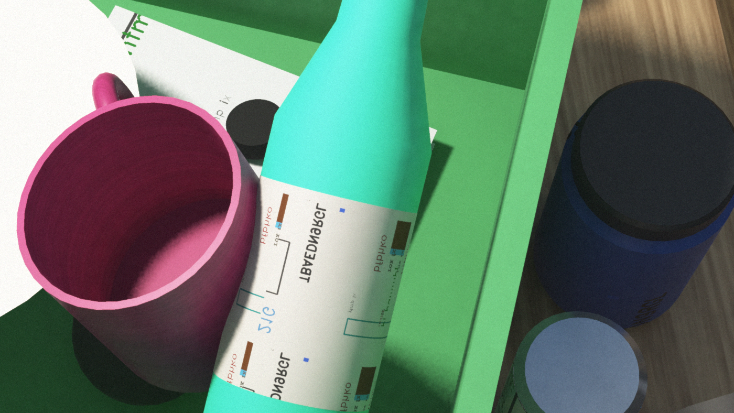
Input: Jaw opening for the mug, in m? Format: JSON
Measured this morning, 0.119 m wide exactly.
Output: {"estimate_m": 0.119}
